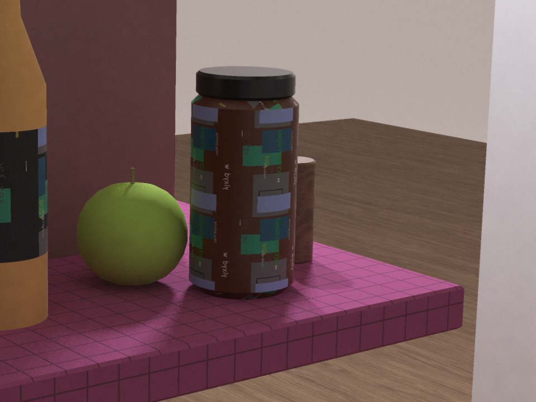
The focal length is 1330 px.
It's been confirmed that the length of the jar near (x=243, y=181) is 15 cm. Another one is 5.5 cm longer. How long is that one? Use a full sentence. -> Going by the figure you gave, it's 20.5 cm.
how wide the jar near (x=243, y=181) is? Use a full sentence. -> The physical width of the jar near (x=243, y=181) comes out to 6.8 cm.
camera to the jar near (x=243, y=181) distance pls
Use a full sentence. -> In camera coordinates, the jar near (x=243, y=181) has a depth of 83.6 cm.
